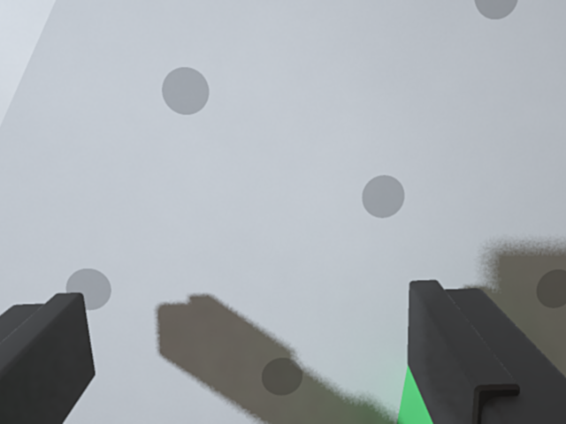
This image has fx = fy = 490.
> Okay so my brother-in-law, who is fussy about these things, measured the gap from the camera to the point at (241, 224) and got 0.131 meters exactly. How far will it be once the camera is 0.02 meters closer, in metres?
0.111 meters
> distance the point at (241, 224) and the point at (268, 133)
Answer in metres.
0.025 meters
